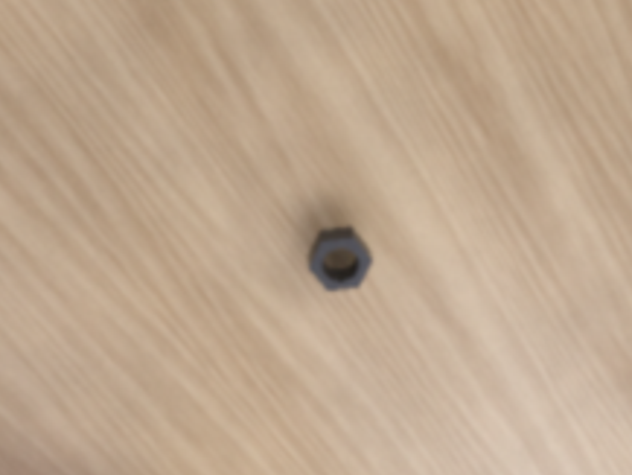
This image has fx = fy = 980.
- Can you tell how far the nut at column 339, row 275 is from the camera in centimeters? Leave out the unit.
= 22.9
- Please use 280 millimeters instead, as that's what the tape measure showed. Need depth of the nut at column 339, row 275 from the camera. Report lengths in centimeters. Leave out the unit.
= 28
